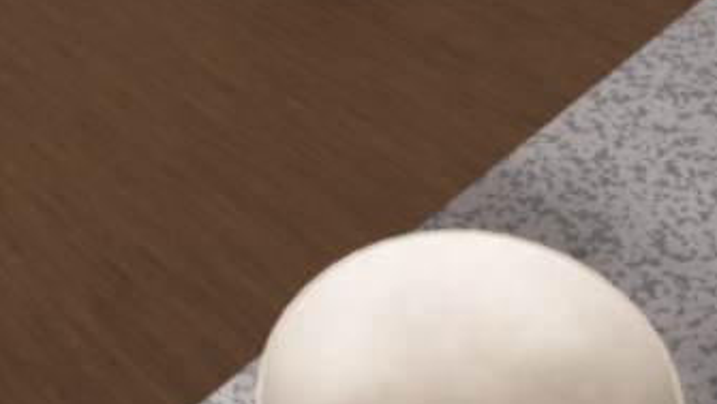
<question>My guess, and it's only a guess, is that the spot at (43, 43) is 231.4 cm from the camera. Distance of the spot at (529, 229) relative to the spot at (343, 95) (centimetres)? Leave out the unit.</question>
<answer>158.3</answer>
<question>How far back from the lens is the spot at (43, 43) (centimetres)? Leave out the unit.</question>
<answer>229.5</answer>
